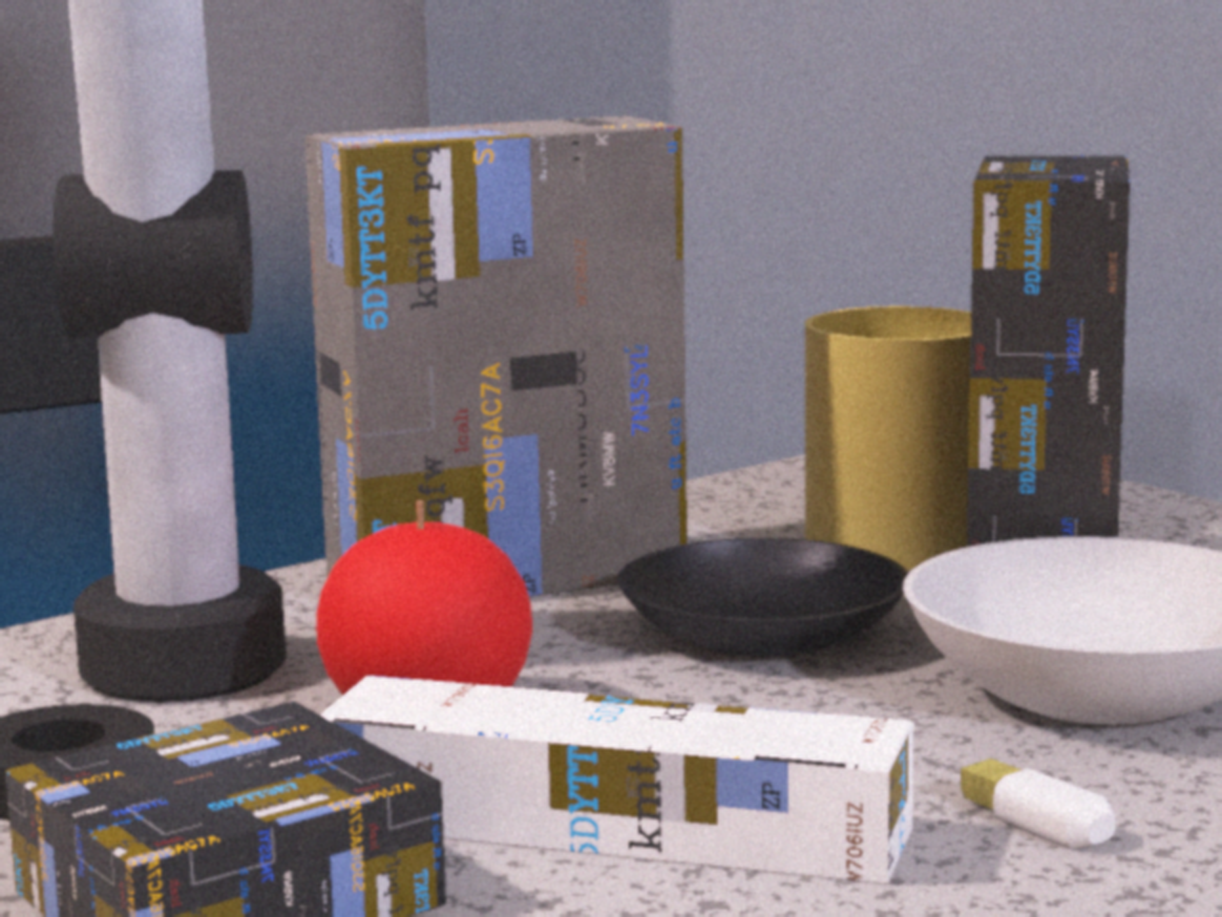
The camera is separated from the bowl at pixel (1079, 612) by 92.9 centimeters.
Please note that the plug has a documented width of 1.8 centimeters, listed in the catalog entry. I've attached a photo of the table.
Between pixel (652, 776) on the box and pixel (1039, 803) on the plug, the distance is 12.3 centimeters.
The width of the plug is 1.8 centimeters.
